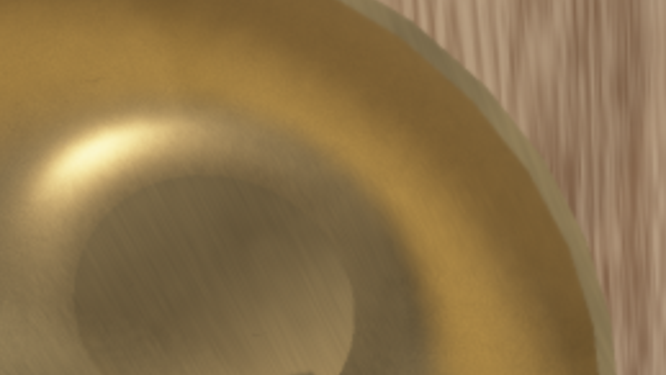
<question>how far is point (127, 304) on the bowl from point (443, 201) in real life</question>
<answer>85 millimeters.</answer>
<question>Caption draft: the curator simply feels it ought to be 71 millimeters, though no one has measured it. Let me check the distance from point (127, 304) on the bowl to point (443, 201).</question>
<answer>85 millimeters.</answer>
